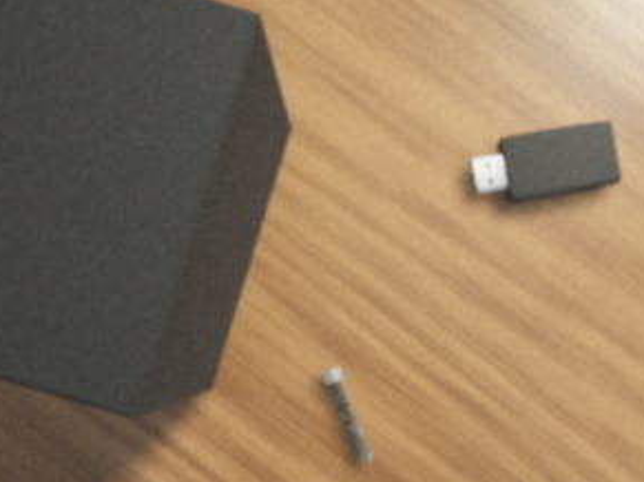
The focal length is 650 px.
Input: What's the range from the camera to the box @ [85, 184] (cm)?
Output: Close to 9.8 centimetres.
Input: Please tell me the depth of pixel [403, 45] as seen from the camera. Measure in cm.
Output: It's 15.5 centimetres away.
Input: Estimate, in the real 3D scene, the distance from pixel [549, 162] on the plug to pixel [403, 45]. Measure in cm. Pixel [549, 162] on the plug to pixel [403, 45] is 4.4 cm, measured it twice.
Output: From what you told me, 4.4 centimetres.
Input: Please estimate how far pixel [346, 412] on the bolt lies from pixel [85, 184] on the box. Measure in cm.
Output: Straight line: 7.5 centimetres.
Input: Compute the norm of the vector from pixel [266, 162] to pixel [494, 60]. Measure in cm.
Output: 6.2 centimetres
